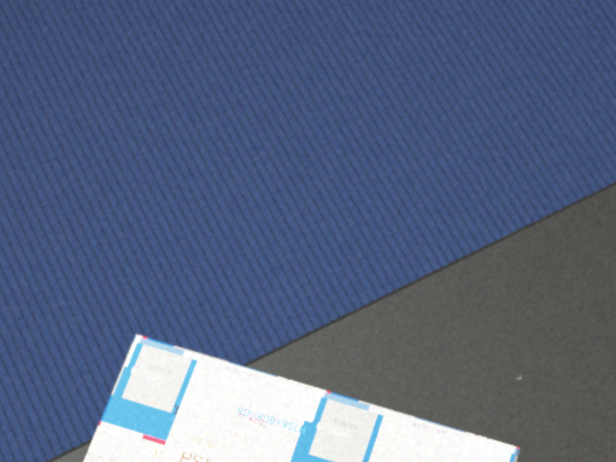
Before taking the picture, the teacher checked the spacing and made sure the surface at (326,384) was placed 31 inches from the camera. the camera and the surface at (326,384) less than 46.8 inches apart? yes
